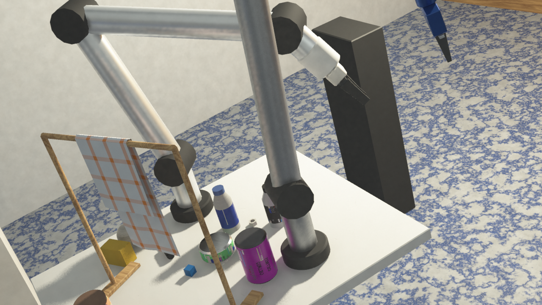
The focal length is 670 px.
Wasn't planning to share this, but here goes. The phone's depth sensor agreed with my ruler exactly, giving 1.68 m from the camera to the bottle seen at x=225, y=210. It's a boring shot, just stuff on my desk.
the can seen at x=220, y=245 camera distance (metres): 1.62
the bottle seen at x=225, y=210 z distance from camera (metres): 1.68
